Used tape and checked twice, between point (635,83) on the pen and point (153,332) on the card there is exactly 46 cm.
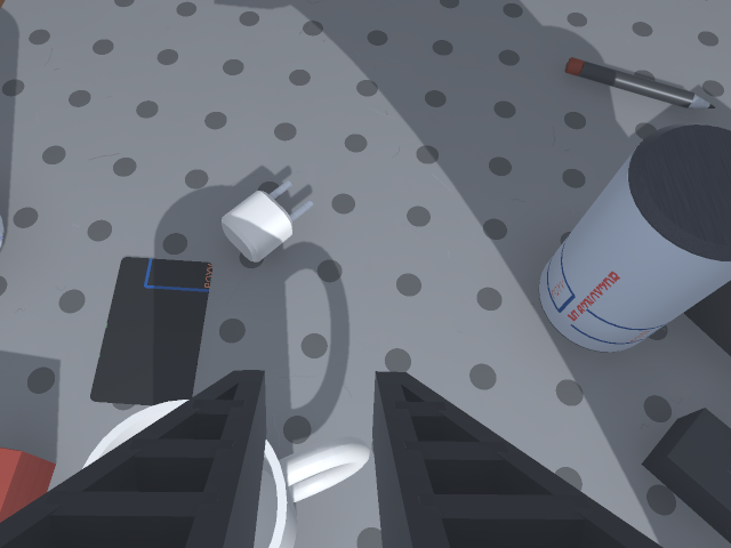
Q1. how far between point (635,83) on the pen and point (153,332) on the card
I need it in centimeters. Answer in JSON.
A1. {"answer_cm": 46}

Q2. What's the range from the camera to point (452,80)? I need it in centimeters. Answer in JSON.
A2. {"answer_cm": 56.7}

